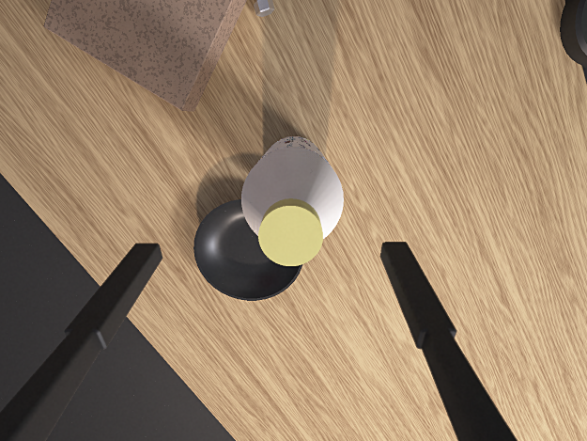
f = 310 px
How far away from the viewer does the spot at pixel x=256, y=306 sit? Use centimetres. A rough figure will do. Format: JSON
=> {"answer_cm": 39}
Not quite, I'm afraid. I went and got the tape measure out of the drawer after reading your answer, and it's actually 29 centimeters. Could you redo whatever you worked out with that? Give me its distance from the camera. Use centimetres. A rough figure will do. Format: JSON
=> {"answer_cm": 29}
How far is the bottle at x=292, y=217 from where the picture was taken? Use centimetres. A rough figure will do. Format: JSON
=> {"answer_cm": 10}
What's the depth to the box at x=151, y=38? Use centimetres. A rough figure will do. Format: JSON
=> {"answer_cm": 20}
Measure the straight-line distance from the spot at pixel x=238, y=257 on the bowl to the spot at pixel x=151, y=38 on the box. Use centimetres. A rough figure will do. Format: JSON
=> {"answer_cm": 17}
